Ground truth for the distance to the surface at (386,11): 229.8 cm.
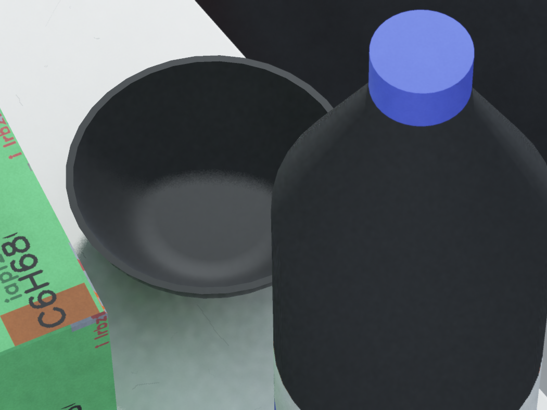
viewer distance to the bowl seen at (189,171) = 125.5 cm
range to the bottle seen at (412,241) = 92.9 cm
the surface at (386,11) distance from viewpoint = 229.8 cm
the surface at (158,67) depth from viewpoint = 124.9 cm
